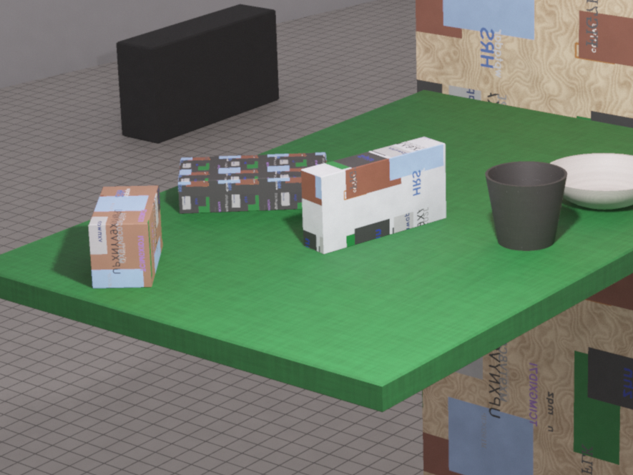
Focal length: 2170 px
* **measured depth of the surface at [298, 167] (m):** 2.57
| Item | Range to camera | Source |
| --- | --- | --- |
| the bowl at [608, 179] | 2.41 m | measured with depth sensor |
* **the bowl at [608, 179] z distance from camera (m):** 2.41
